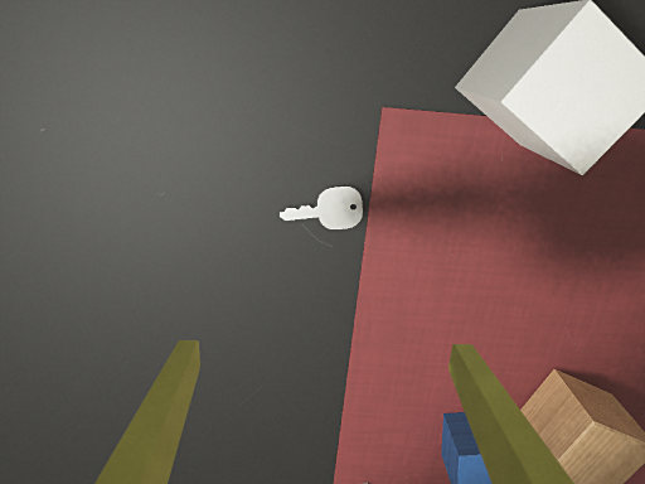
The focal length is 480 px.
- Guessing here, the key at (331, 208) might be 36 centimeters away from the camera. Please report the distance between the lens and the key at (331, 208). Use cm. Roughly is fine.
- 29 centimeters
